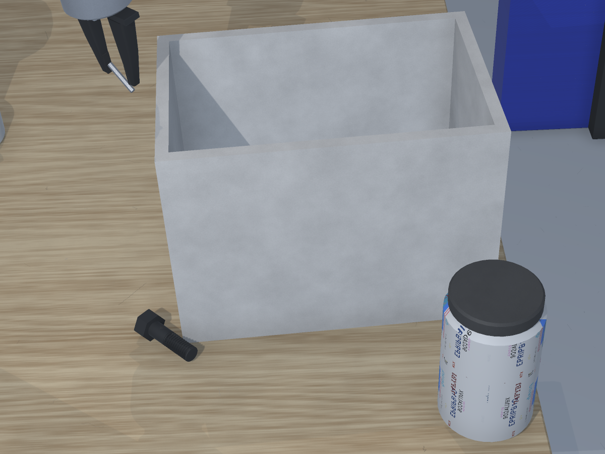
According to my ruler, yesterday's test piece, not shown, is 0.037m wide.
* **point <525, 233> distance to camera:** 2.396m
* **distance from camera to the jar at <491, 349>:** 0.888m
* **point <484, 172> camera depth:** 0.968m
